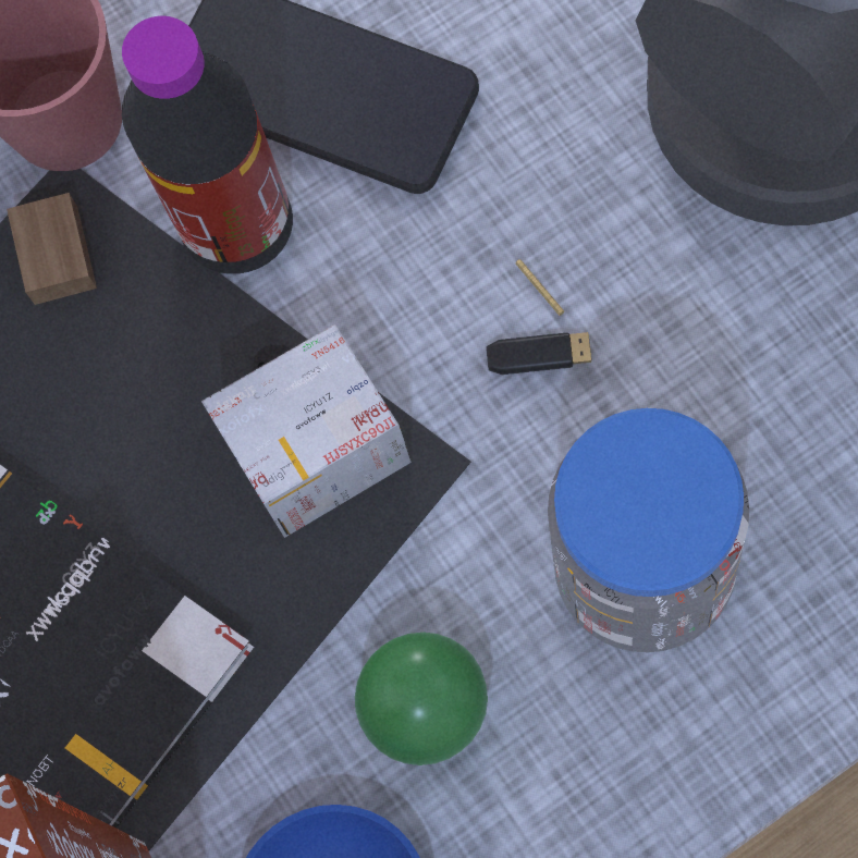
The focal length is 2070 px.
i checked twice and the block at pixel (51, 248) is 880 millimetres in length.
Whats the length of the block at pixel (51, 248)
That 880 millimetres doesn't fit this picture. I'd estimate 47 millimetres.
